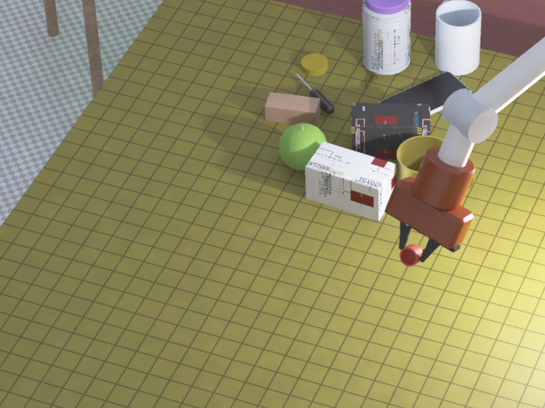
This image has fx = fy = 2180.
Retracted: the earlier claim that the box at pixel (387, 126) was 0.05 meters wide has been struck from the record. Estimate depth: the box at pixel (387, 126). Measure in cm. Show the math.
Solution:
True span ≈ 12.6 cm
Edge pixels: (351, 131), (429, 131)
Span in the image = 429 - 351 = 78 px
Distance from the camera = focal length × true span / span in the image = 2180 × 12.6 / 78 = 352.2 cm
